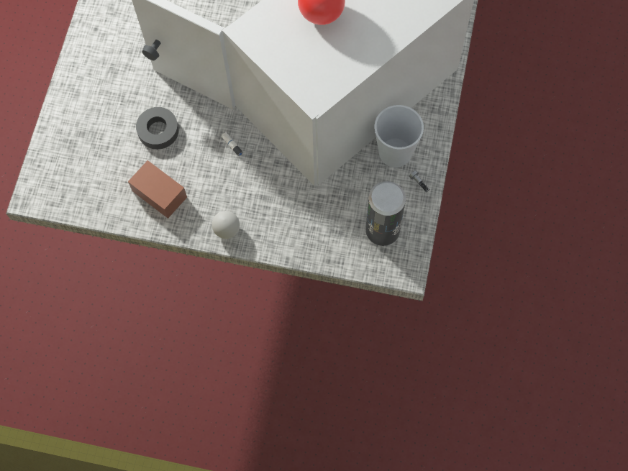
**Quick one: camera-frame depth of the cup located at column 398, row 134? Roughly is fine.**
Estimated at 5 feet.

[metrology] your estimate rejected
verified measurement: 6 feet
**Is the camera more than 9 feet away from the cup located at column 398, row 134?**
no

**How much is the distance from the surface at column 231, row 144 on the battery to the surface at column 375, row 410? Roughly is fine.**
3 feet

